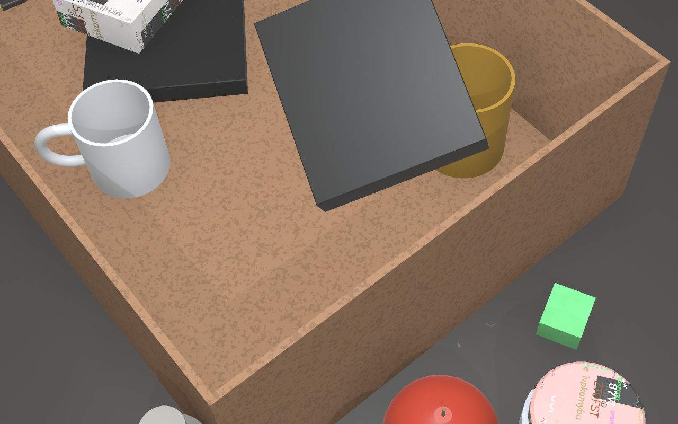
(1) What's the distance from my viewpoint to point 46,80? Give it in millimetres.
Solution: 926 millimeters
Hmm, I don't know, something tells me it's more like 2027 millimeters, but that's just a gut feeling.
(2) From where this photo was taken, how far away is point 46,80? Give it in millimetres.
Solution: 926 millimeters
